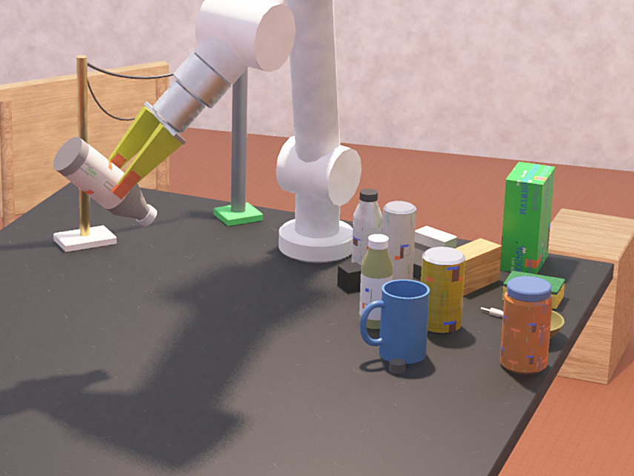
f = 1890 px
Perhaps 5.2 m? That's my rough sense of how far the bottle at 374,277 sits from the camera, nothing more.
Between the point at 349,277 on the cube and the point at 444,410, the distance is 0.43 m.
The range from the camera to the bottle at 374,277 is 2.89 m.
